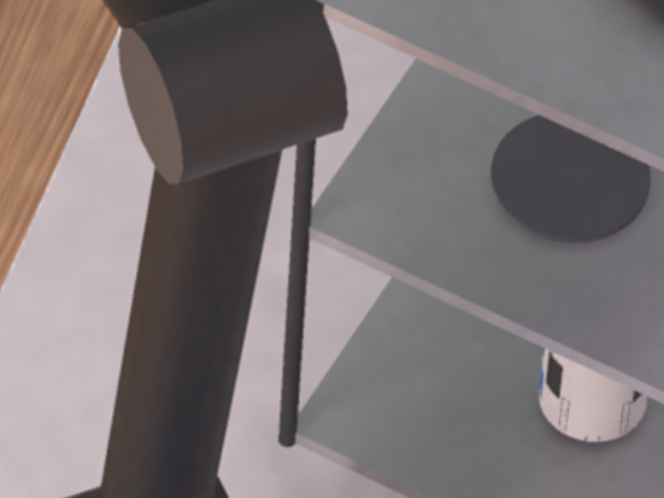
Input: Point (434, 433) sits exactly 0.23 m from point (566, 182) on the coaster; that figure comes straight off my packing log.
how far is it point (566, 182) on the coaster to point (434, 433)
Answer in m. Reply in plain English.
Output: I get 0.23 m.
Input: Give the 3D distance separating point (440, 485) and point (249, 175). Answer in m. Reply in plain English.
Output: Straight line: 0.71 m.
